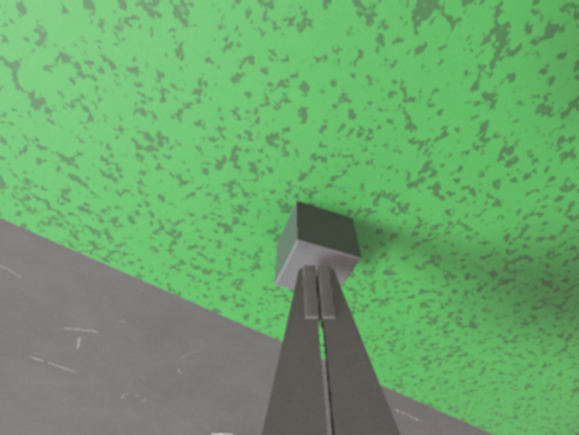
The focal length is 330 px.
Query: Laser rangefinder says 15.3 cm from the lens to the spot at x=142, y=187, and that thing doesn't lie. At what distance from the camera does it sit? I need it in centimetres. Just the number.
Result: 15.3
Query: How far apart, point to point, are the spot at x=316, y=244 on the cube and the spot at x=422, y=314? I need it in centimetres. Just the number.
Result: 11.4
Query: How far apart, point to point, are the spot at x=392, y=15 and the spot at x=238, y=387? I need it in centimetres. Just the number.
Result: 27.2
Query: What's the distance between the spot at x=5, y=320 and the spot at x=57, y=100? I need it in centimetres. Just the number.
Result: 17.7
